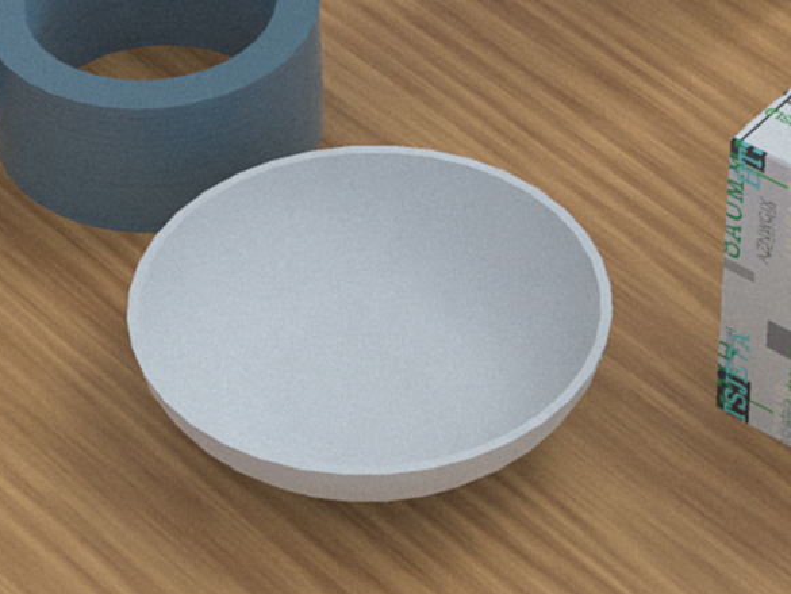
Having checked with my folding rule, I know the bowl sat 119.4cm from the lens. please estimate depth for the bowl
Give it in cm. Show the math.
Distance from the camera ≈ 119.4 cm (given)
There's nothing to calculate: the depth is 119.4 cm.
